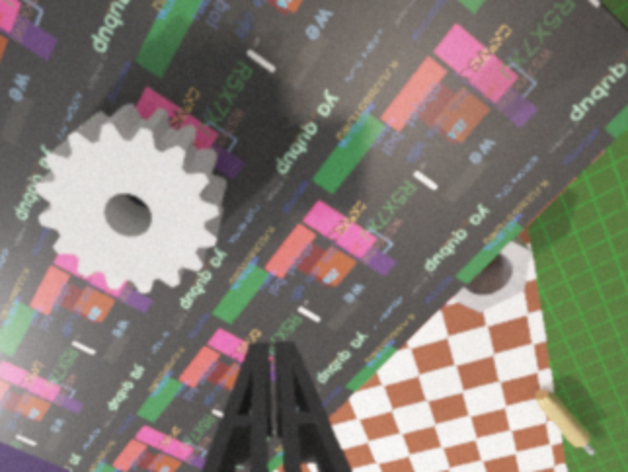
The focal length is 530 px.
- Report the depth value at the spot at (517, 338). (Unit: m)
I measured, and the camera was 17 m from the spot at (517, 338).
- About 0.254 m, going by the photo. Is 17 m a typo?
